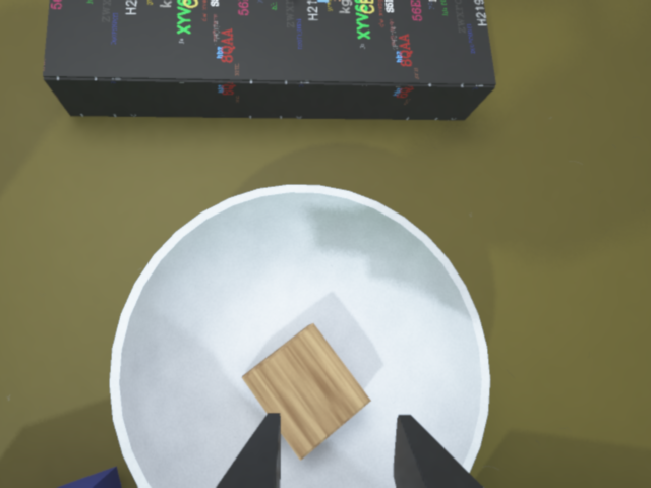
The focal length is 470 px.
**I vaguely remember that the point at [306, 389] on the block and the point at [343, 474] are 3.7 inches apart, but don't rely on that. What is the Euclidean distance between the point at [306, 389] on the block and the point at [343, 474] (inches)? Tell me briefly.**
Estimated: 1.5 inches.

